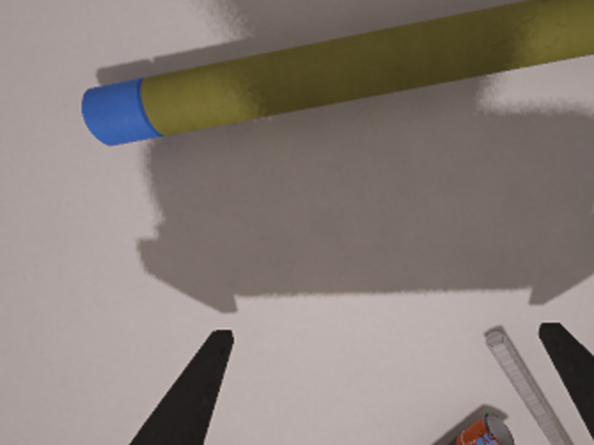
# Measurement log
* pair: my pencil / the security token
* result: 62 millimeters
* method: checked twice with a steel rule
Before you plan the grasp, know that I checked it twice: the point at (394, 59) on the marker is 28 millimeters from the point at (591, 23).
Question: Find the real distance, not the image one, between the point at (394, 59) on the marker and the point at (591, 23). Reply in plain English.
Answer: Straight-line distance, the point at (394, 59) on the marker to the point at (591, 23): 28 millimeters.

